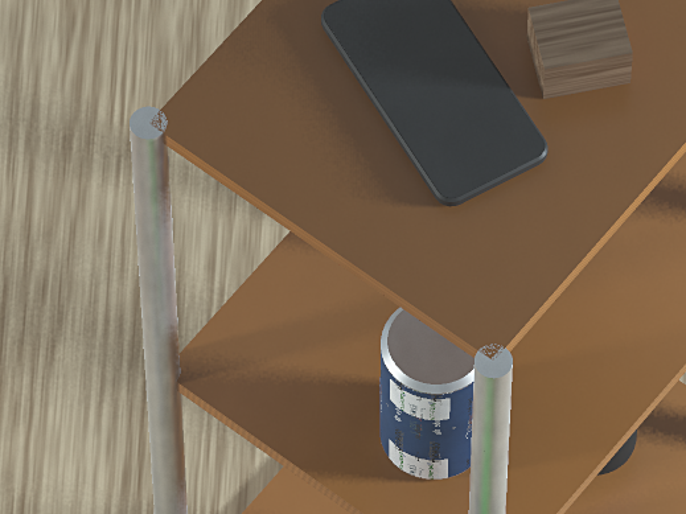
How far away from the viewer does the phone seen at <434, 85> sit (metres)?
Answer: Around 3.57 m.
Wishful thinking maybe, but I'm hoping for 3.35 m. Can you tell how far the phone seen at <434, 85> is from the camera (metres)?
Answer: Its depth is about 3.57 m.
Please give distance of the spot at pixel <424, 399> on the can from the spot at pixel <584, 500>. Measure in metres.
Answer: I get 0.45 m.
